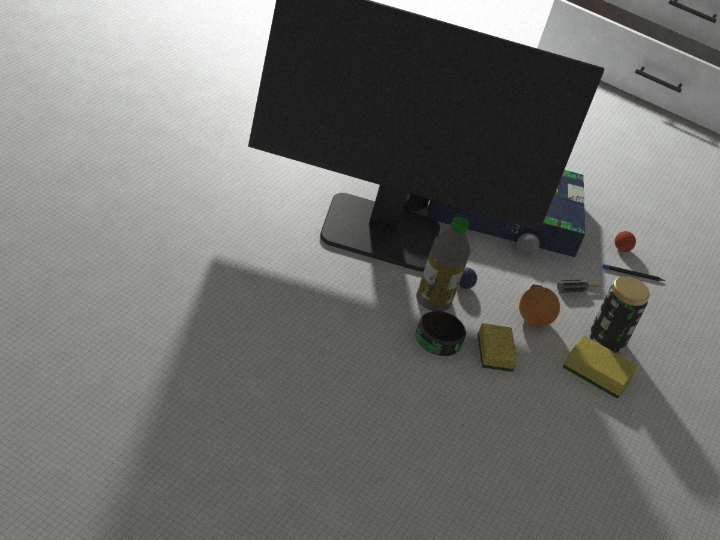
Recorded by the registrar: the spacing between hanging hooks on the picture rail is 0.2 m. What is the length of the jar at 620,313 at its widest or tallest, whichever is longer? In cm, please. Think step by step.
Depth ≈ 212.6 cm
Edge pixels: (603, 345), (636, 279)
Span in the image = √((636 - 603)² + (345 - 279)²) = 74 px
Focal length ≈ 1180 px
Actual span = depth × span in the image / focal length = 212.6 × 74 / 1180 = 13.3 cm
